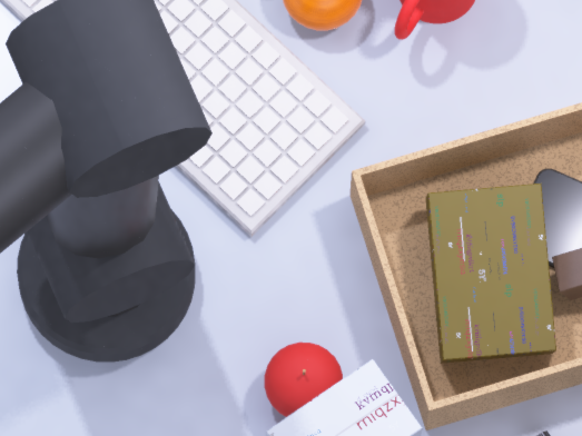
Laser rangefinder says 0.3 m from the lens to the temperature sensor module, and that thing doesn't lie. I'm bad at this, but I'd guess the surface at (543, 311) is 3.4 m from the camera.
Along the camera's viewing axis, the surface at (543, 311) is 3.9 m out.
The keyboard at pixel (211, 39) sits 4 m from the camera.
